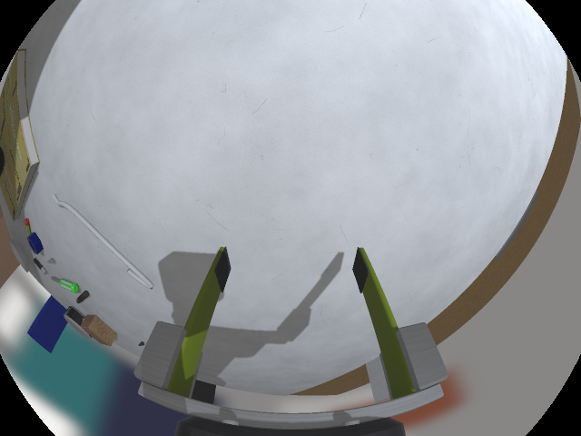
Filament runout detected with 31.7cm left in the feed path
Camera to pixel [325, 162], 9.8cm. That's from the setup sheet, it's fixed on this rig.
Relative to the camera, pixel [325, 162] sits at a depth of 9.8cm.
